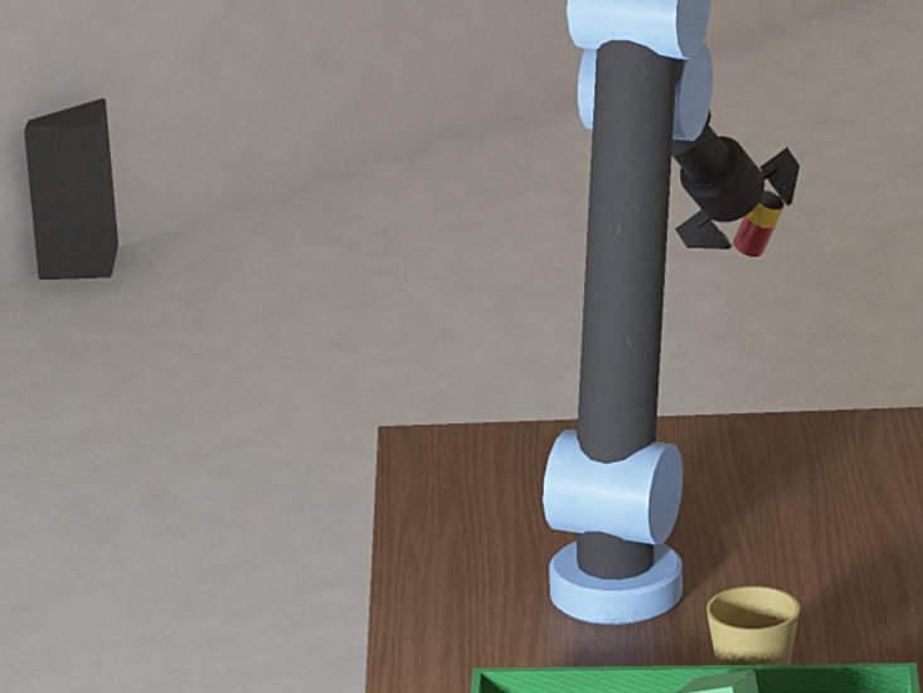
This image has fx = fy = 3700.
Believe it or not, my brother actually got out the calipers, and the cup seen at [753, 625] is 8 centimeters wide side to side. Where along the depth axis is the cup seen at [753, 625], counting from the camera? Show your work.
Actual span ≈ 8.0 cm (as stated)
Opposite edges: (709, 625), (796, 625)
Span in pixels = 796 - 709 = 87 px
Distance from the camera = focal length × actual span / span in pixels = 3700 × 8.0 / 87 = 340.2 cm
